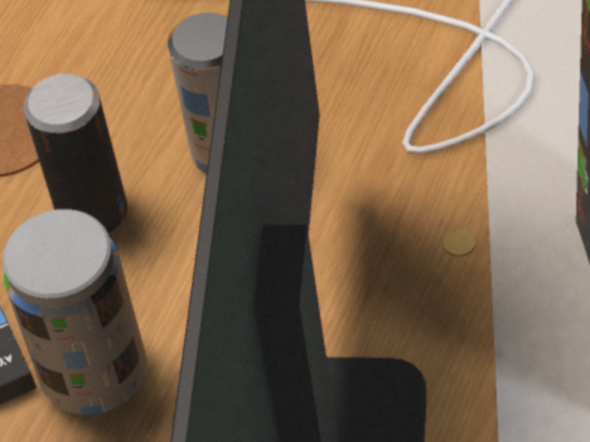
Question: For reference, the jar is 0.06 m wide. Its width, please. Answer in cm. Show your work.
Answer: Physical span = 6.0 cm (as stated)
There's nothing to calculate: the width is 6.0 cm.
